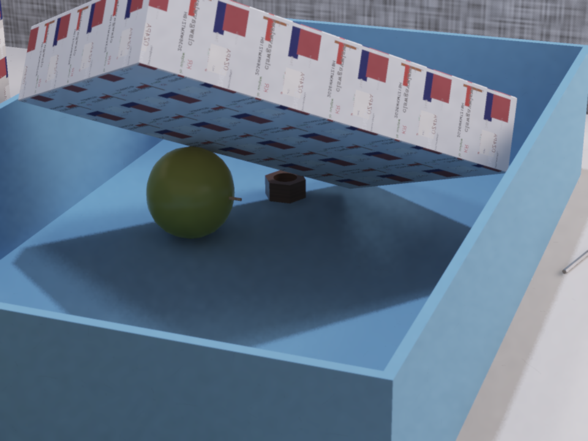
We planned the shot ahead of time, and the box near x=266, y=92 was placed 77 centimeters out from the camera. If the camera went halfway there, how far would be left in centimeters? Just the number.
38.5

